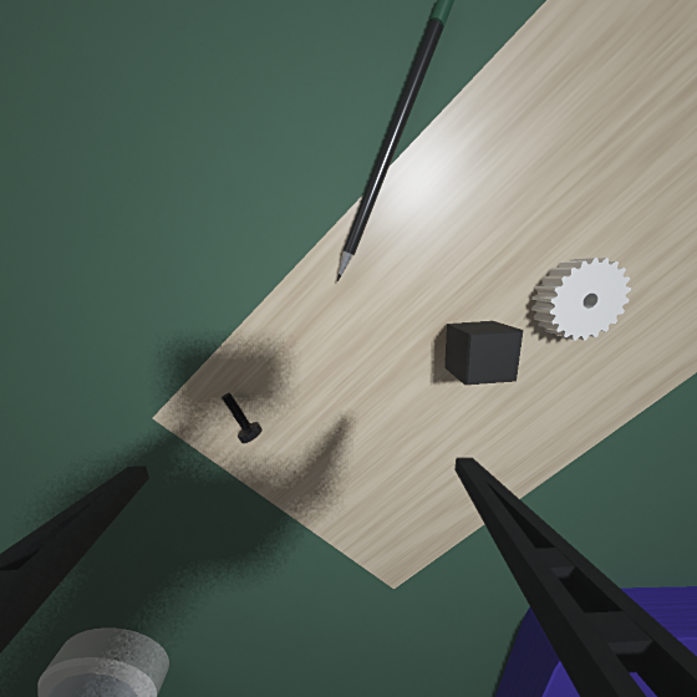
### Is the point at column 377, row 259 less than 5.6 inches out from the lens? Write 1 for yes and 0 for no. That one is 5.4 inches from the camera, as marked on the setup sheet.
1

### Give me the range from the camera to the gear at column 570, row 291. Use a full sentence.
Along the camera's viewing axis, the gear at column 570, row 291 is 5.3 inches out.

